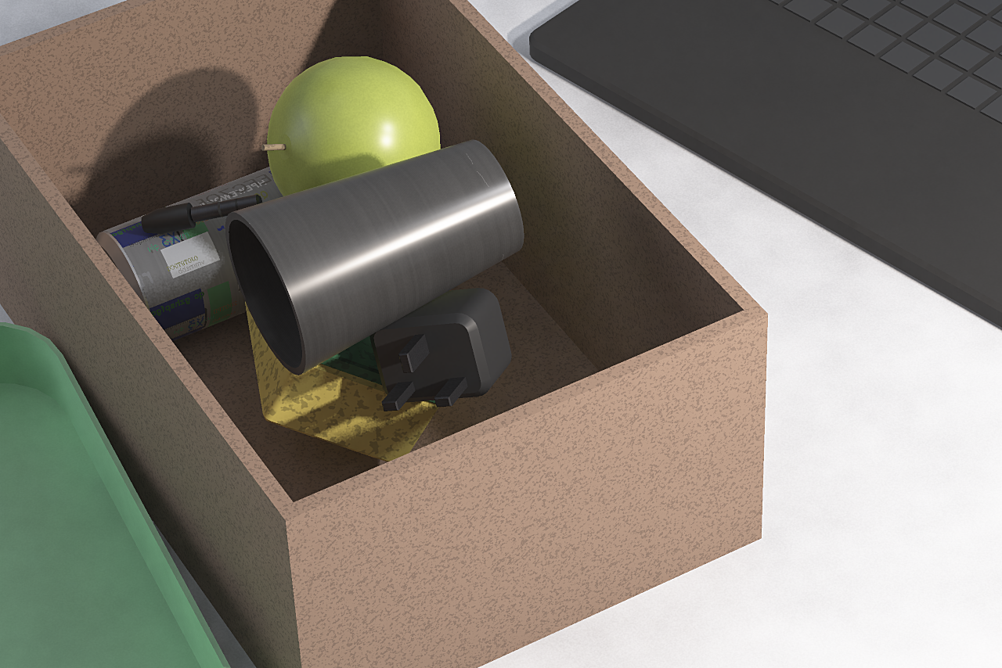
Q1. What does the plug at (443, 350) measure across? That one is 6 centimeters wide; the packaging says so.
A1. 6 centimeters

